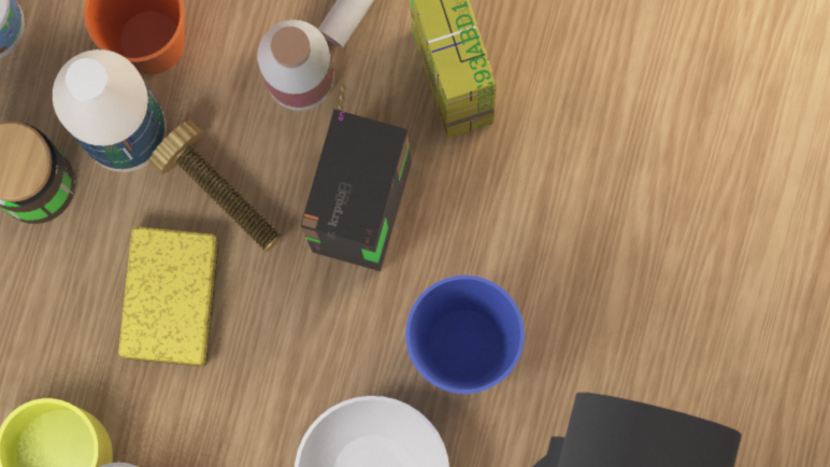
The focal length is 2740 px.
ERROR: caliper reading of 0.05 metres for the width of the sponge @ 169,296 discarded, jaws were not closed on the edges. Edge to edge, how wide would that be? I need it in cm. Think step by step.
Depth ≈ 217.5 cm
Edge pixels: (124, 291), (212, 301)
Span in pixels = √((212 - 124)² + (301 - 291)²) = 89 px
Physical span = depth × span in pixels / focal length = 217.5 × 89 / 2740 = 7.1 cm
